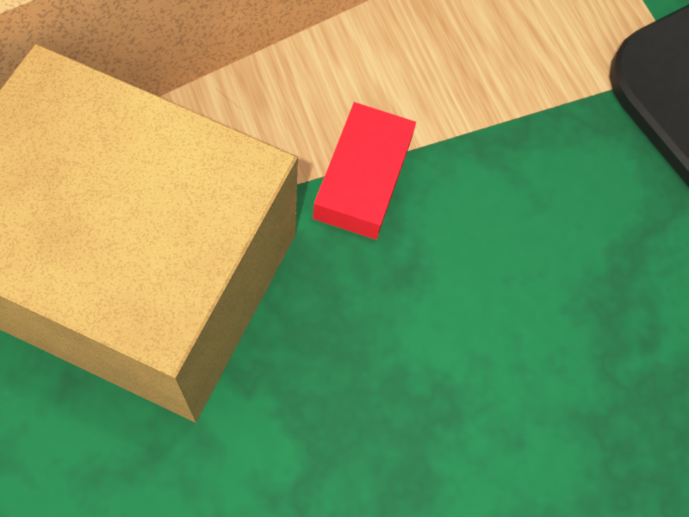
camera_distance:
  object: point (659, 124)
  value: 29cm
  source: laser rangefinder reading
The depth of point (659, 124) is 29cm.
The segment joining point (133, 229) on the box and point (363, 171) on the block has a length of 8.8cm.
